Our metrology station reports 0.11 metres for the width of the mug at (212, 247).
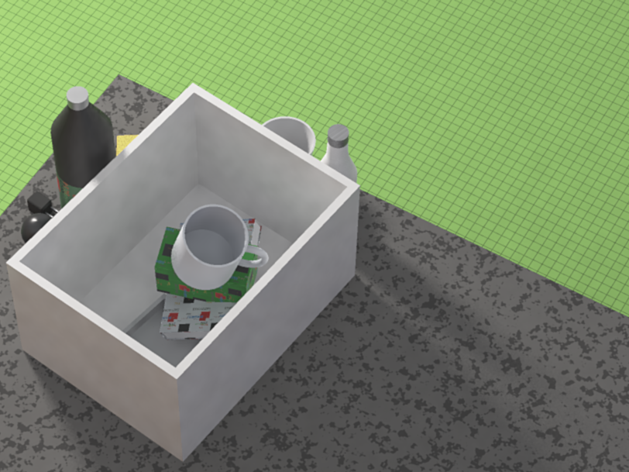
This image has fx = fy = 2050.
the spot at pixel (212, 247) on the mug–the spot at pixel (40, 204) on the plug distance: 0.33 metres
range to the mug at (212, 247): 2.79 metres
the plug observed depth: 2.99 metres
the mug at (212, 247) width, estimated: 0.11 metres
